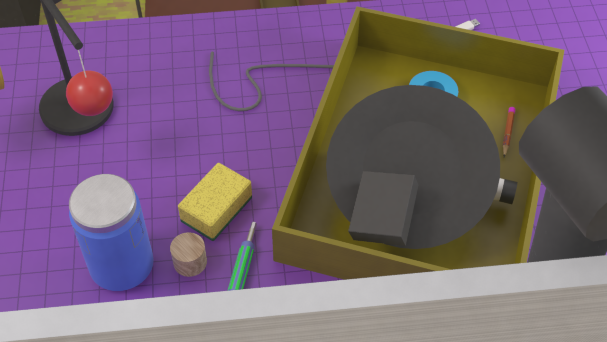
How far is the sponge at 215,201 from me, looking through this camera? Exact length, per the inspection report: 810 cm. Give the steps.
810 cm can't be right, so I'll go by the picture.
Physical size ≈ 9.2 cm
Edges: (191, 228), (238, 174)
Size in the image = √((238 − 191)² + (228 − 174)²) = 72 px
Focal length ≈ 910 px
Distance = focal length × physical size / size in the image = 910 × 9.2 / 72 = 116.3 cm
